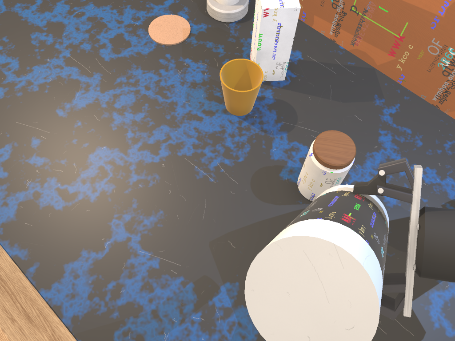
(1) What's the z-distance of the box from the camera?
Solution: 79.3 centimetres
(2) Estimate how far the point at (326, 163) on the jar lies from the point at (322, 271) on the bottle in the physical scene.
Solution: 44.6 centimetres
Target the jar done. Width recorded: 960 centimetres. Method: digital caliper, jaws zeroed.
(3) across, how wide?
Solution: That 960 centimetres doesn't fit this picture. I'd estimate 7.3 centimetres.
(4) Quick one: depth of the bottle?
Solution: 21.9 centimetres
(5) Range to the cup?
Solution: 85.8 centimetres
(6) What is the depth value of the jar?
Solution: 64.7 centimetres
